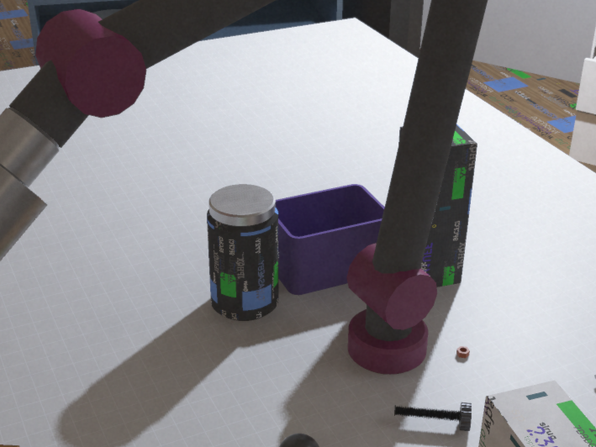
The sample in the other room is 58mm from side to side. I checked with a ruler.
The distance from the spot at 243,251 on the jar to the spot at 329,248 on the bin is 132mm.
